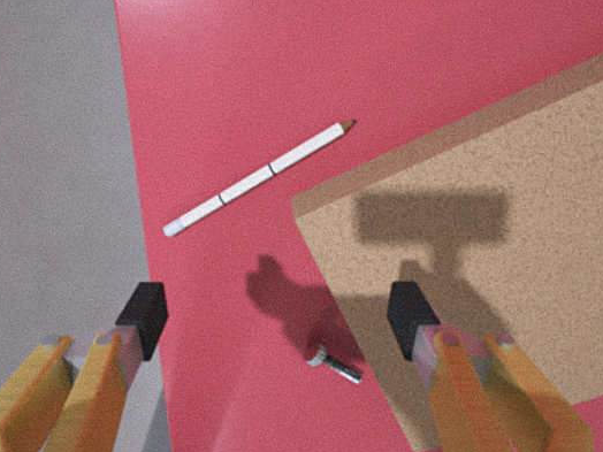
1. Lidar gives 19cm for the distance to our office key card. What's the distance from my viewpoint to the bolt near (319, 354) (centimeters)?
26.3cm
